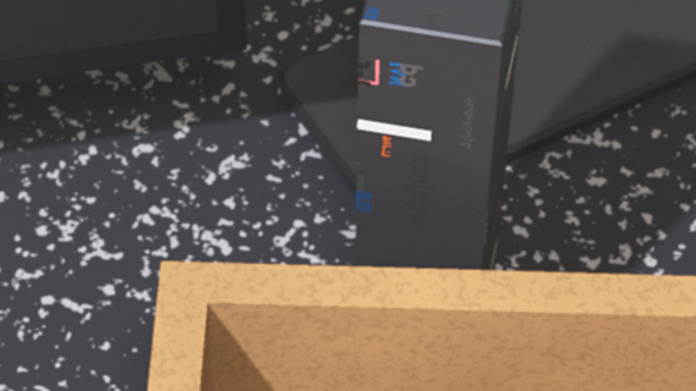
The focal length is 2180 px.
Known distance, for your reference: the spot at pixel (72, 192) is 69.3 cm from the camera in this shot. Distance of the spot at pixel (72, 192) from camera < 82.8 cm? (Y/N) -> Y
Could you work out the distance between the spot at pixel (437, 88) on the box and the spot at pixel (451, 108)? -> ~0.7 cm
